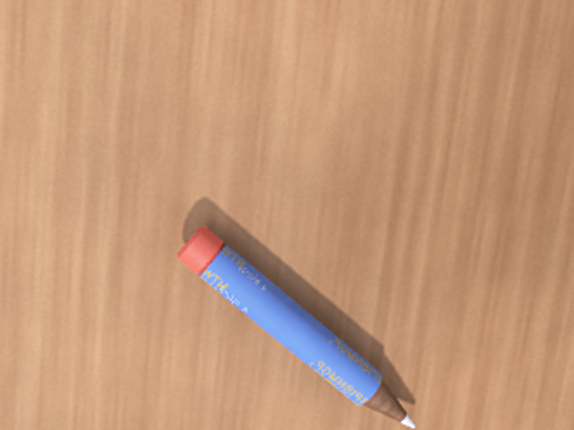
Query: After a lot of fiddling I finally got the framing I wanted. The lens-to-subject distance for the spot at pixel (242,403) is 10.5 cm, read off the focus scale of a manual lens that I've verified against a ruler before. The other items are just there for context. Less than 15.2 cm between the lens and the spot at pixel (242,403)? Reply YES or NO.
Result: YES
